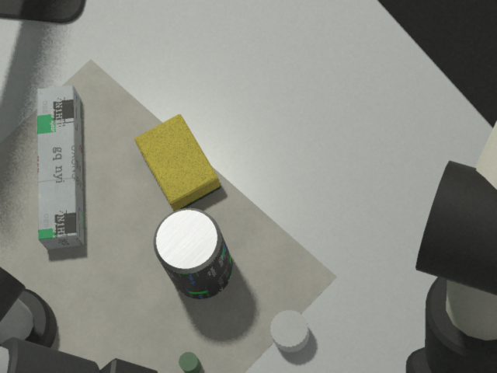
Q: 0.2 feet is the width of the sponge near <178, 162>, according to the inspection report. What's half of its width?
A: 0.1 feet
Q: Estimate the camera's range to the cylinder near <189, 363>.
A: ~3.9 feet
